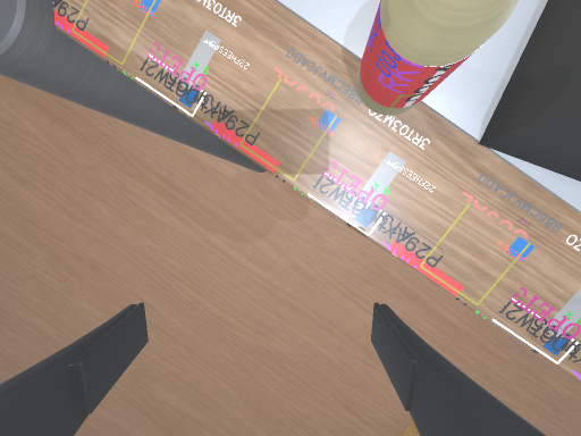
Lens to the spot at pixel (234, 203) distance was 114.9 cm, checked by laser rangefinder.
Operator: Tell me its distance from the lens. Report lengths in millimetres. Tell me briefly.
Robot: From what you told me, 1149 mm.
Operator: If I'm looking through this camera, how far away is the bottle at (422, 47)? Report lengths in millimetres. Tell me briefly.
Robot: It's 99 mm away.
